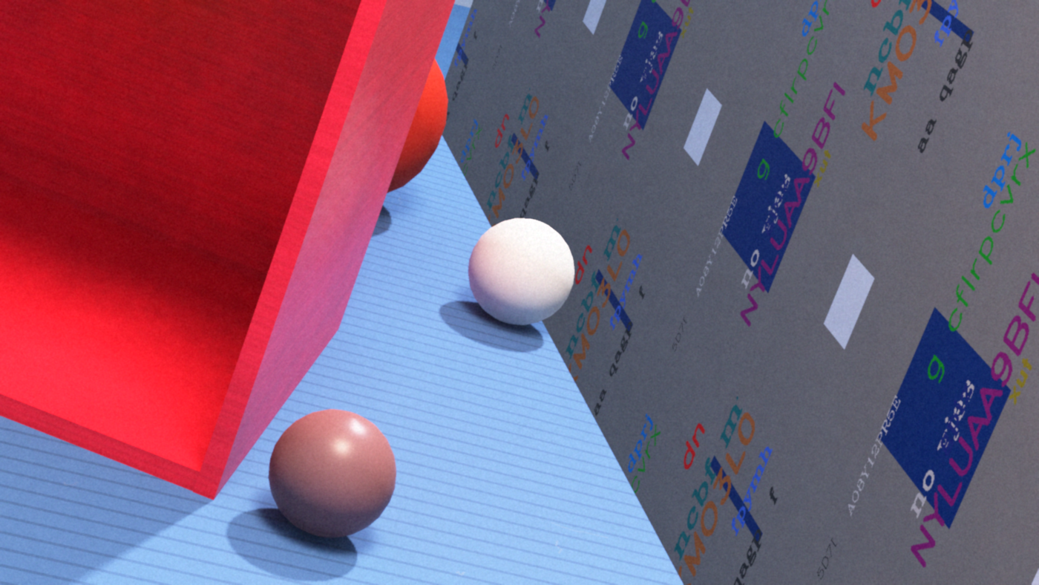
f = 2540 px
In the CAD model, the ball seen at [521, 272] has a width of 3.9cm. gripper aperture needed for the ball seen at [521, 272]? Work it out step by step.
Actual size ≈ 3.9 cm (given)
No estimate is needed, so the answer is 3.9 cm.
